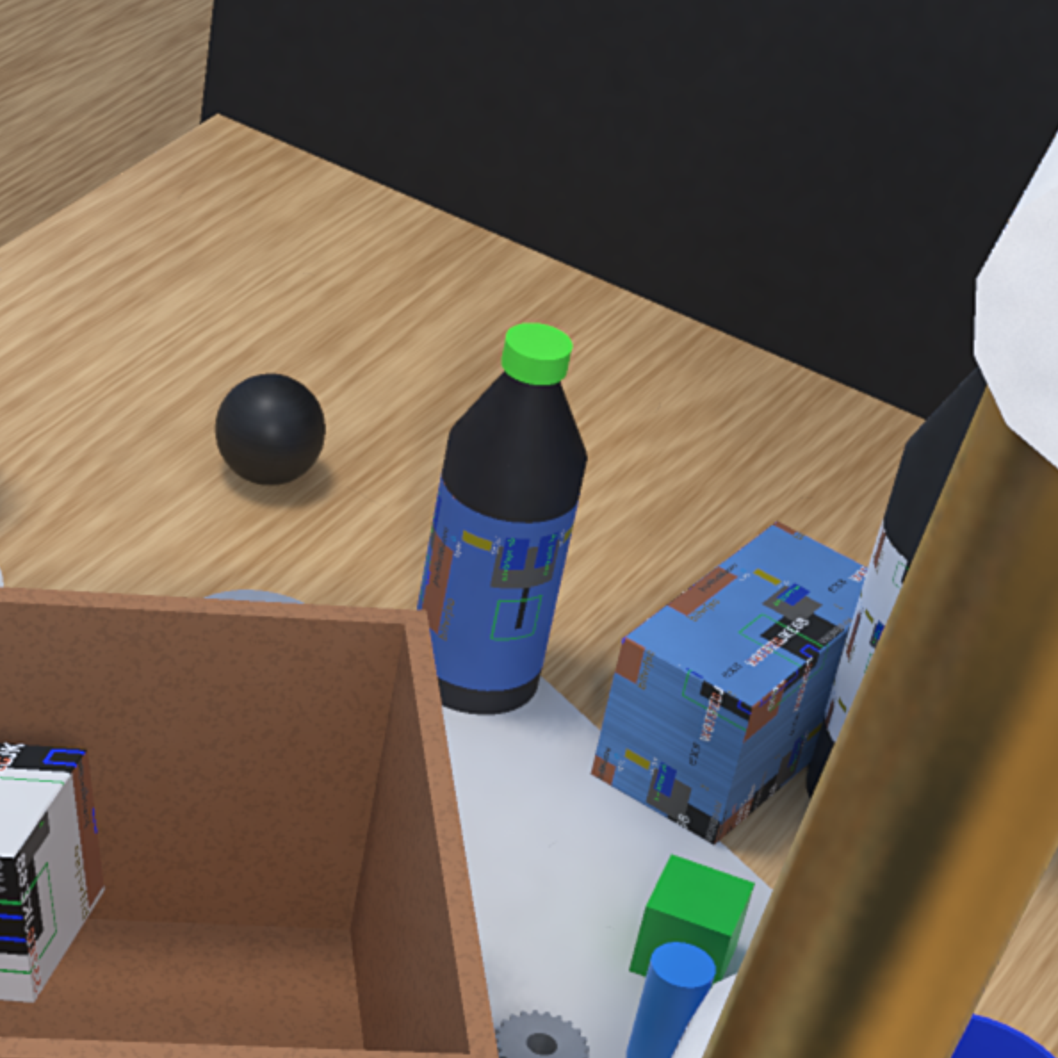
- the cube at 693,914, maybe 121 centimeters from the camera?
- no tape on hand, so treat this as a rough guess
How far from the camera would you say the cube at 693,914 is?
The distance between the lens and the cube at 693,914 is 133 centimeters.

